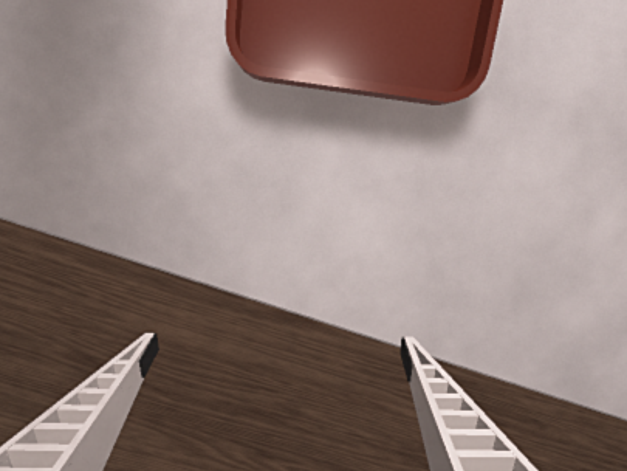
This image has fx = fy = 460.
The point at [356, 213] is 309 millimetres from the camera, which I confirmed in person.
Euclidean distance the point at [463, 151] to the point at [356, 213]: 79 millimetres
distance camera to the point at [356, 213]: 309 millimetres
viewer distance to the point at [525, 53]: 293 millimetres
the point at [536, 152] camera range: 305 millimetres
